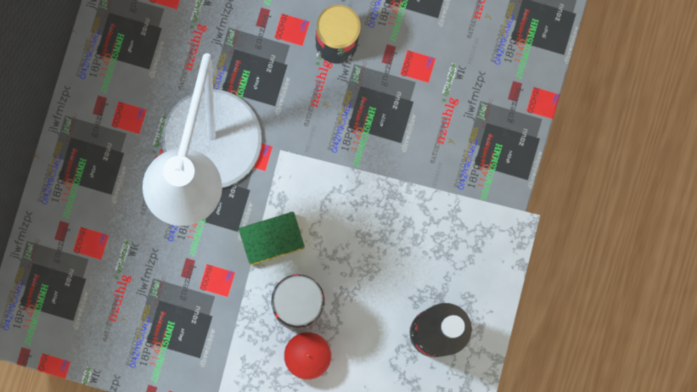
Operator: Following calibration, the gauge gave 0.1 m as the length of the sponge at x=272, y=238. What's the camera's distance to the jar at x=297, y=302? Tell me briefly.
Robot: In camera coordinates, the jar at x=297, y=302 has a depth of 2.6 m.
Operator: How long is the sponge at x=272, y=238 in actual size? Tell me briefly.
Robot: The longest visible dimension of the sponge at x=272, y=238 is 0.1 m.
